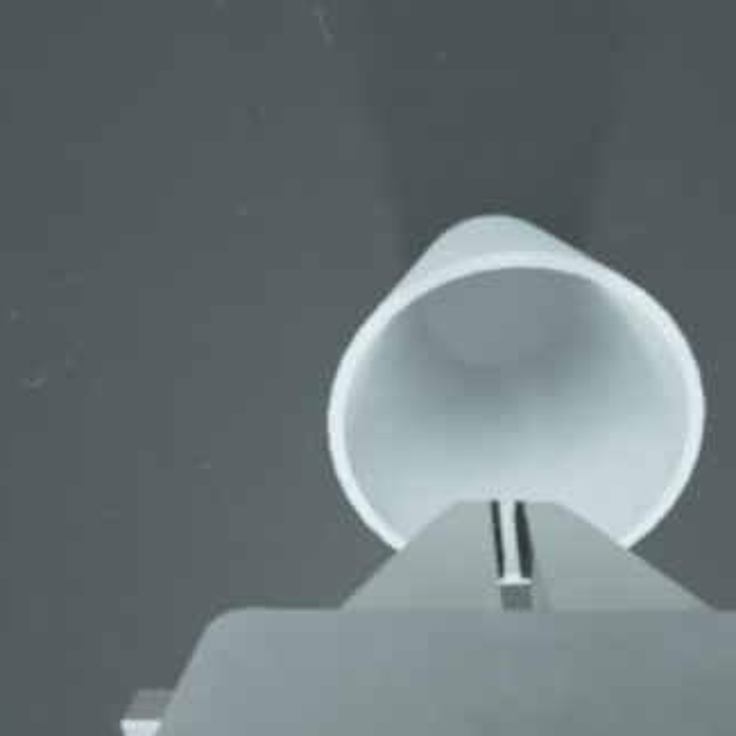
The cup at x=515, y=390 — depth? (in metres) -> ~0.243 meters
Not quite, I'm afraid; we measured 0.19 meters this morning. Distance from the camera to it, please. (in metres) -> 0.19 meters
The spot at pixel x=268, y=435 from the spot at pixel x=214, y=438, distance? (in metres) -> ~0.018 meters
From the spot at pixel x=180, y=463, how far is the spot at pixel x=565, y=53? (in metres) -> ~0.17 meters
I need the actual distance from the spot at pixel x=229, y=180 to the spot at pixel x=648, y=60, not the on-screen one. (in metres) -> ~0.116 meters
